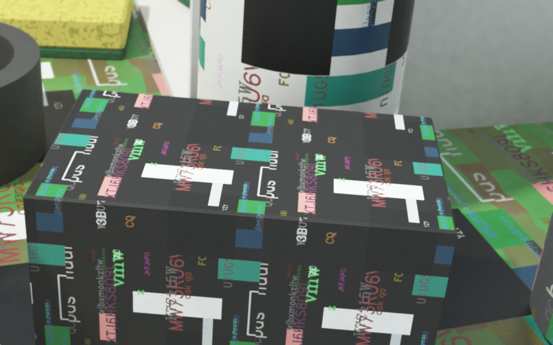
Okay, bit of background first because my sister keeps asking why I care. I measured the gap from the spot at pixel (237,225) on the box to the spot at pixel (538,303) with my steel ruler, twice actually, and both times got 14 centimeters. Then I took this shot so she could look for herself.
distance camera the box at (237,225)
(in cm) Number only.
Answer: 27.3
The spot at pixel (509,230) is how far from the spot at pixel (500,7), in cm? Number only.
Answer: 12.4
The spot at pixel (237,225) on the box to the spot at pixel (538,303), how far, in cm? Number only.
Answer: 14
